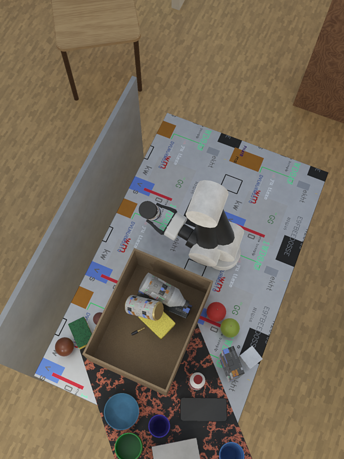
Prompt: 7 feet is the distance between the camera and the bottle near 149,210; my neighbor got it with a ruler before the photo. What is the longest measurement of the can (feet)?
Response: It's 0.5 feet long.

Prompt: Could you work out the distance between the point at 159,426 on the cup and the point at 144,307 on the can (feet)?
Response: Straight line: 1.6 feet.

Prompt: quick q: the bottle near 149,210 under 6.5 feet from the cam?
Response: No.

